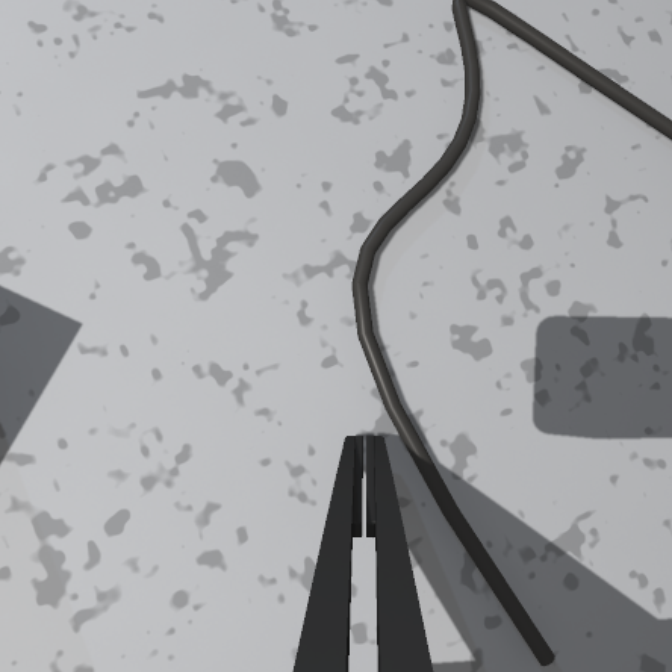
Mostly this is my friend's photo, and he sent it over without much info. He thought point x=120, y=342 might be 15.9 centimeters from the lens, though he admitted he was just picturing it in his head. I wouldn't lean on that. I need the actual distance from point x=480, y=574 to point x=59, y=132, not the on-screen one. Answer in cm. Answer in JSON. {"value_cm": 15}
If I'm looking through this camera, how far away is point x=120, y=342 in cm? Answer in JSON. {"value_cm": 13.5}
